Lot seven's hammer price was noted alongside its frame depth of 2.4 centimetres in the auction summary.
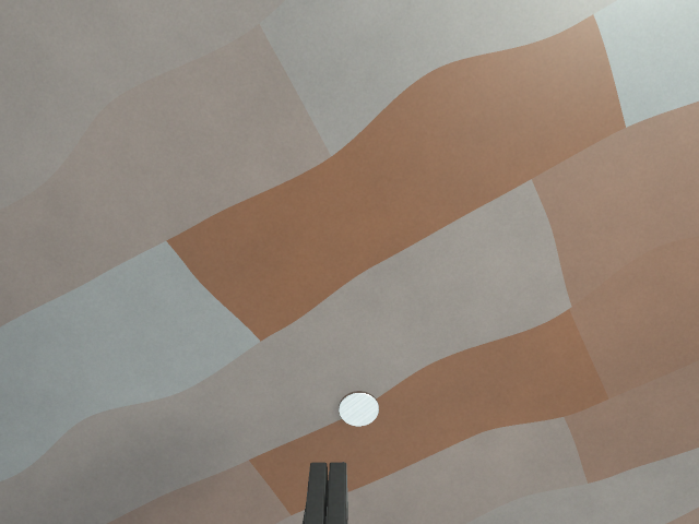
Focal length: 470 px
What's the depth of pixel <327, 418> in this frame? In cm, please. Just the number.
23.3
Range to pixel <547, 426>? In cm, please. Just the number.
23.7
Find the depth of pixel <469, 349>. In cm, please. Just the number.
22.1
